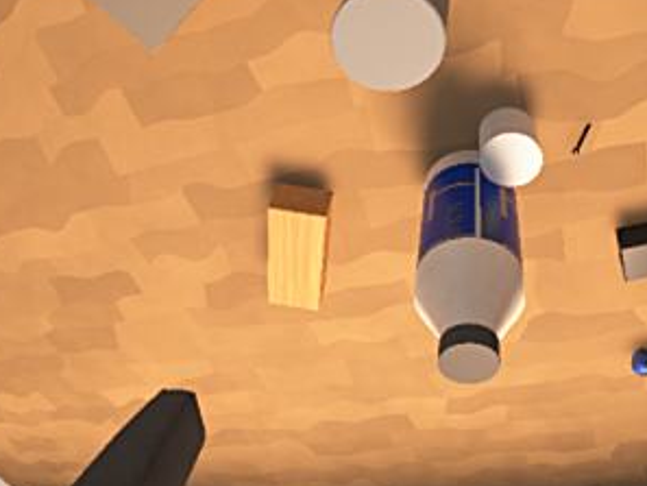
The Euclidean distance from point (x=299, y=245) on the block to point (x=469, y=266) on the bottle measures 14 centimeters.
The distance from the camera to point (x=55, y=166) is 45 centimeters.
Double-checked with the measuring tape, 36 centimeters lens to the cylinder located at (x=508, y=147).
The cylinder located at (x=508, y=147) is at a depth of 36 centimeters.
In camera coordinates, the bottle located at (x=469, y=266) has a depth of 32 centimeters.
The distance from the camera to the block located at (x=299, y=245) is 44 centimeters.
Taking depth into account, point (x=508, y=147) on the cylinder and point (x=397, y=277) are 16 centimeters apart.
